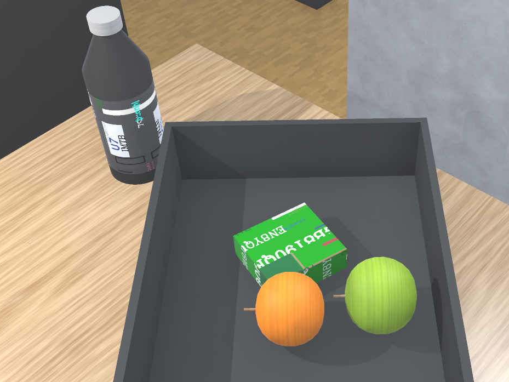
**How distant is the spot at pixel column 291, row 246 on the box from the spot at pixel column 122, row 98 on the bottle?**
8.4 inches

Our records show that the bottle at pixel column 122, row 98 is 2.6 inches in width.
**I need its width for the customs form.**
2.6 inches

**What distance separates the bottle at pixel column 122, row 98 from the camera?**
29.8 inches

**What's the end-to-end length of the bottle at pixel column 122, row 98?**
7.8 inches

